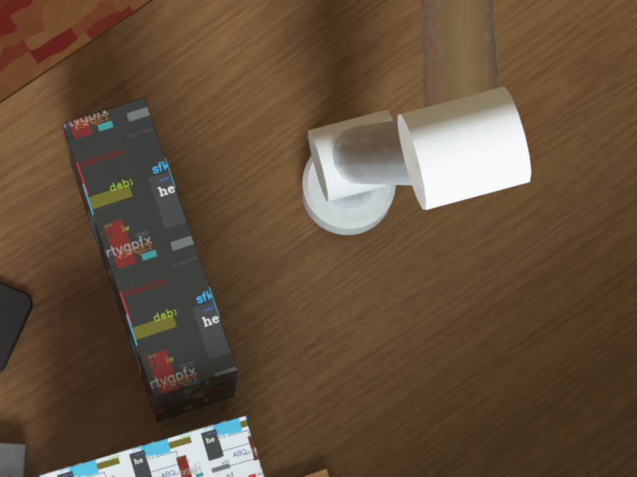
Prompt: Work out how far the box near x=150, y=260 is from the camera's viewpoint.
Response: approximately 1.96 m

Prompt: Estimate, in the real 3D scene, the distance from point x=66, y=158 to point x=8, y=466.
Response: approximately 0.25 m

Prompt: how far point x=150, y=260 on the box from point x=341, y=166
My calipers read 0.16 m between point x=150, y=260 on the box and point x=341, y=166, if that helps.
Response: 0.16 m

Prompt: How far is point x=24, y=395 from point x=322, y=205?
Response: approximately 0.28 m

